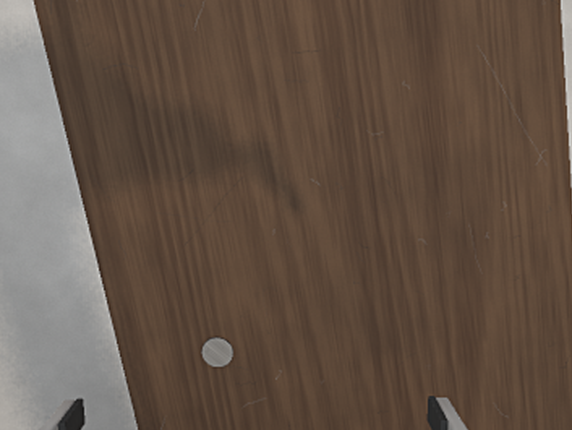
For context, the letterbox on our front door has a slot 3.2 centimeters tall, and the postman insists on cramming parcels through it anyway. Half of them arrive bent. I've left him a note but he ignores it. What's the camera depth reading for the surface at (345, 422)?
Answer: About 35.8 centimeters
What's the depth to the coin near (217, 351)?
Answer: About 35.1 centimeters
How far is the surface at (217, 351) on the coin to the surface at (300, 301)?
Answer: About 6.1 centimeters
